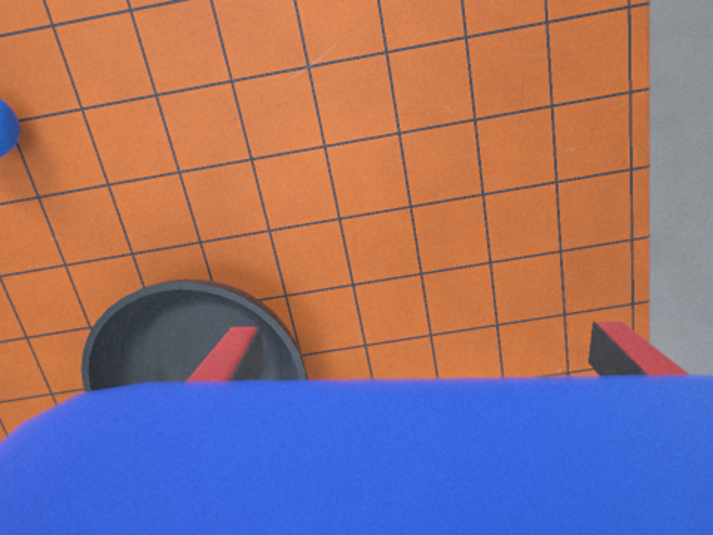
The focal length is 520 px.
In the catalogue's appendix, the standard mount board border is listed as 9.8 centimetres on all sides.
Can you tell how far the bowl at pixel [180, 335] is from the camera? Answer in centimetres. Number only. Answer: 24.8
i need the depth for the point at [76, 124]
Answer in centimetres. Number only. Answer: 22.2
